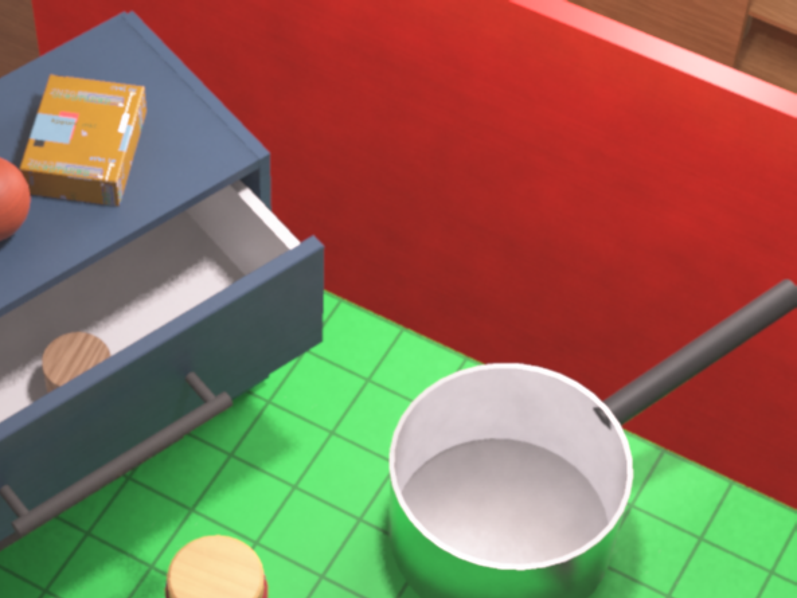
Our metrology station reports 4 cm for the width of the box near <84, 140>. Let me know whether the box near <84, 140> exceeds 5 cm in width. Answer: no
